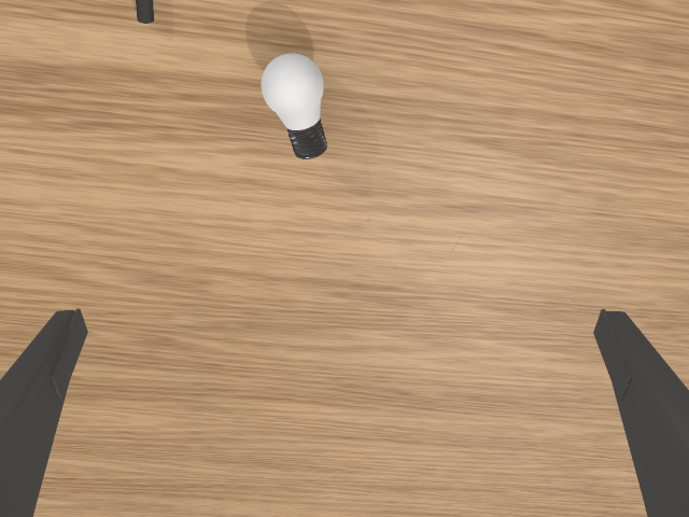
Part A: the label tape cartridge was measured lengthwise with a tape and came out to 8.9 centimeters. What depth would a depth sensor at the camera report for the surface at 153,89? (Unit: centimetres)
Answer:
23.2 centimeters.
